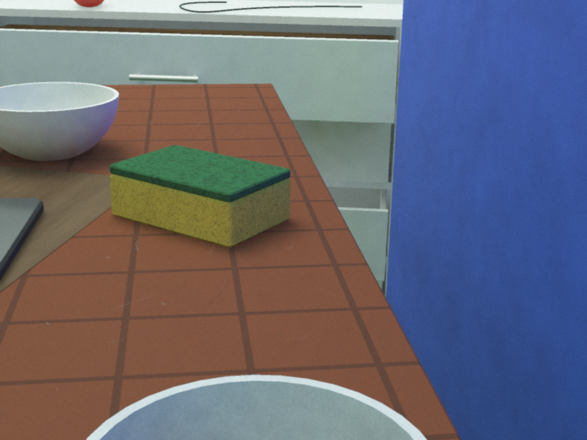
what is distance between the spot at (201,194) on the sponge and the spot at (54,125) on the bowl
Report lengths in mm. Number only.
195
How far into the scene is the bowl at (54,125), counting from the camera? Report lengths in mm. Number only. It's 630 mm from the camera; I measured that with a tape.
630
